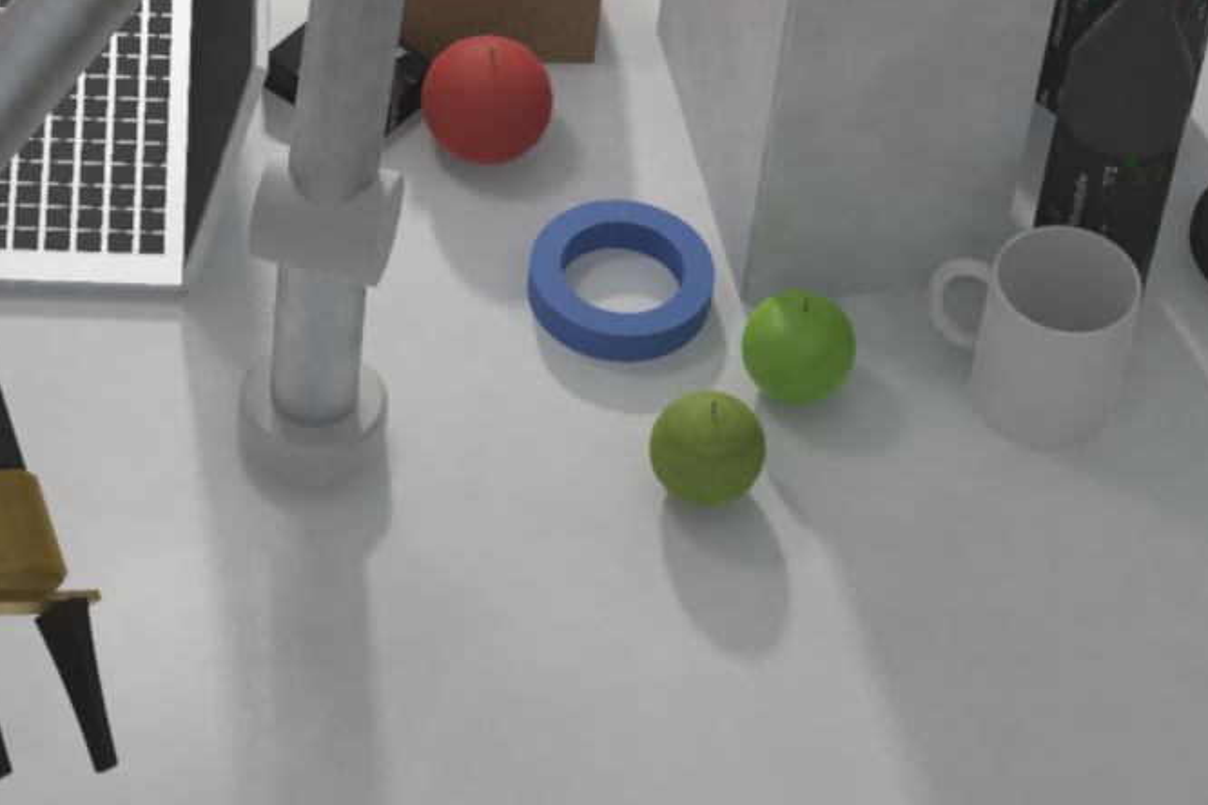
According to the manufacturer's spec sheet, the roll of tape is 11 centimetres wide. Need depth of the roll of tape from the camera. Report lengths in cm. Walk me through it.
Actual span = 11.0 cm (as stated)
Edges: (528, 281), (713, 281)
Span in pixels = 713 − 528 = 185 px
Focal length ≈ 4970 px
Distance from the camera = focal length × actual span ÷ span in pixels = 4970 × 11.0 ÷ 185 = 295.5 cm
